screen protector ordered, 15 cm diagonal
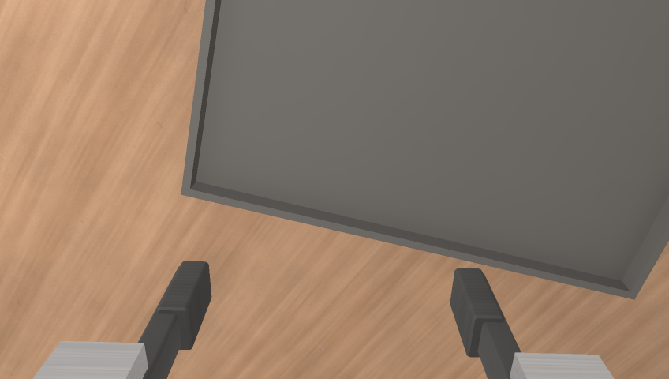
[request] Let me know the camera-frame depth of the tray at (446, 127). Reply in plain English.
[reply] The tray at (446, 127) is at a depth of 24.8 cm.
